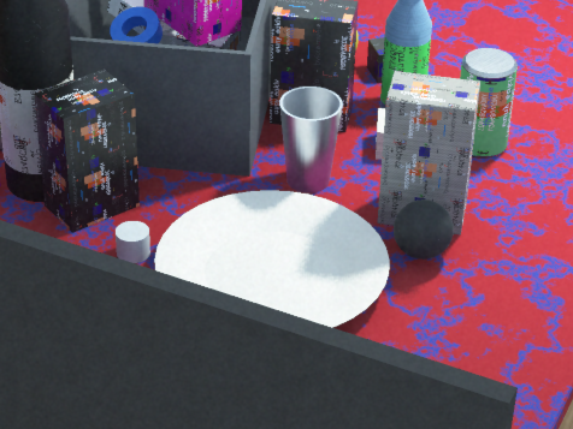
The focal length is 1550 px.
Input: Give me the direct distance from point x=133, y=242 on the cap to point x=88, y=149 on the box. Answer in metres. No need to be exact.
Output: approximately 0.1 m
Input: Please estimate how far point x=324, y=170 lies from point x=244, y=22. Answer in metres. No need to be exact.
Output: approximately 0.4 m
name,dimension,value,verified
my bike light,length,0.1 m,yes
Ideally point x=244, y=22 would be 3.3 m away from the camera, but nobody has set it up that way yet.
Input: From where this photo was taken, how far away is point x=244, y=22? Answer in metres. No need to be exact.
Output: approximately 2.2 m
